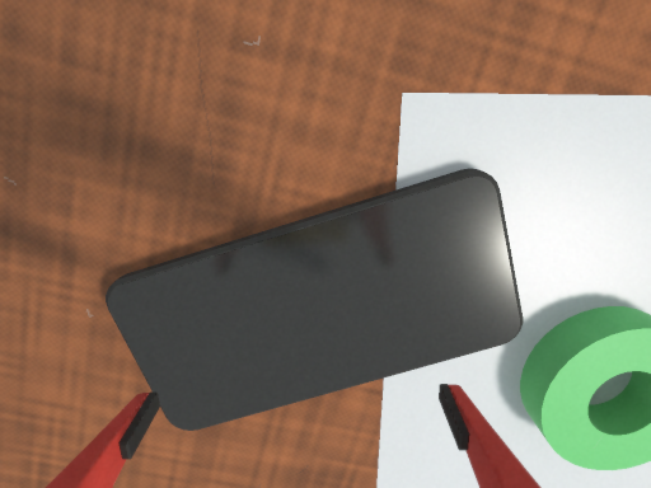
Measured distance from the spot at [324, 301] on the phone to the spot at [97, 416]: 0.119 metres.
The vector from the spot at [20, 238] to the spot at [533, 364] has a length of 0.215 metres.
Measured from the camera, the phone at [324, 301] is 0.166 metres away.
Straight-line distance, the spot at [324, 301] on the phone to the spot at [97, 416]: 0.119 metres.
